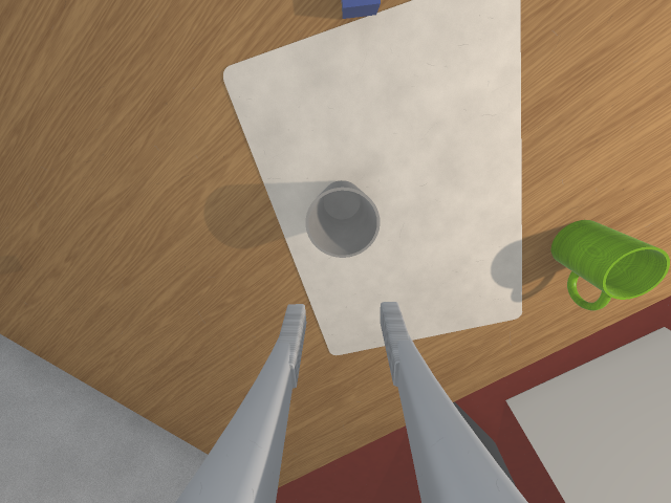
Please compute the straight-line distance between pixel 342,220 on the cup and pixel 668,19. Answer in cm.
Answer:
38.5 centimetres.
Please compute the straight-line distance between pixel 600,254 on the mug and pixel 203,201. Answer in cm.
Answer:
47.8 centimetres.
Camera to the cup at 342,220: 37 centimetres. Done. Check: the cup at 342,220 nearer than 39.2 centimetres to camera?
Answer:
Yes.
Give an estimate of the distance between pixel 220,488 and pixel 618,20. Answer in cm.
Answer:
47.8 centimetres.
